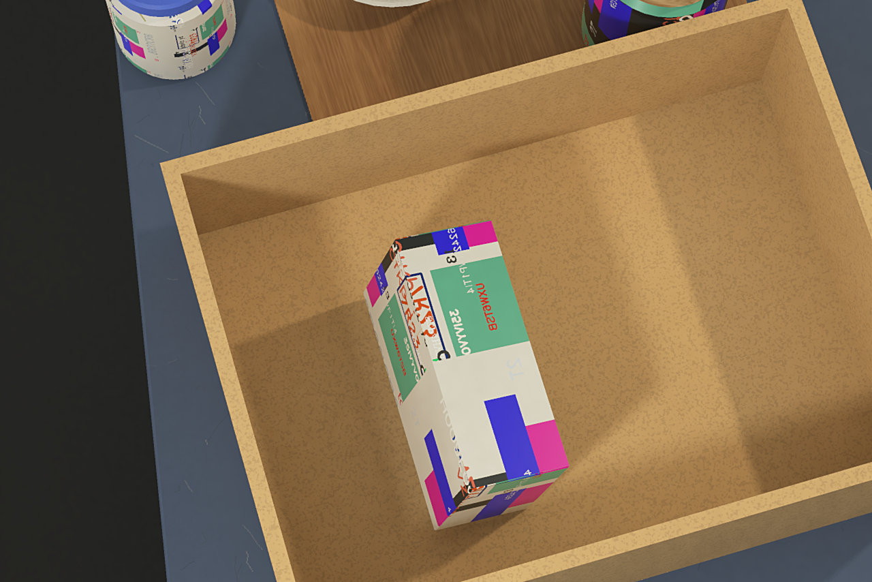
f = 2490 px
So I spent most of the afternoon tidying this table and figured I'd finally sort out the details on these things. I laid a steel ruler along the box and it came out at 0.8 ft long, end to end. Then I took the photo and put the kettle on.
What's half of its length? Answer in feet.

0.4 ft

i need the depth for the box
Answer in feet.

6.5 ft

